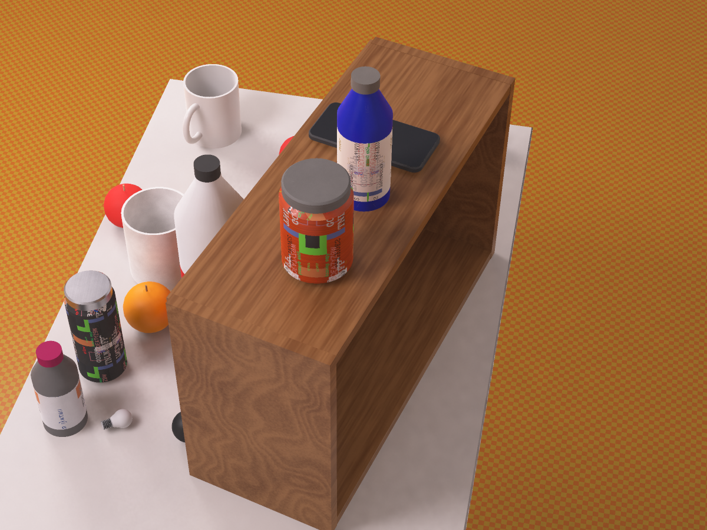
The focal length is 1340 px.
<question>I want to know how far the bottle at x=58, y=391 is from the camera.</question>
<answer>5.1 feet from the camera.</answer>
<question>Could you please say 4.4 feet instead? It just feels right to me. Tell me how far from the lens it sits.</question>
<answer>Around 5.1 feet.</answer>
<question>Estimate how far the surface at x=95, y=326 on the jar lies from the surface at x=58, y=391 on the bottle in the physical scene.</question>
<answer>Straight line: 0.3 feet.</answer>
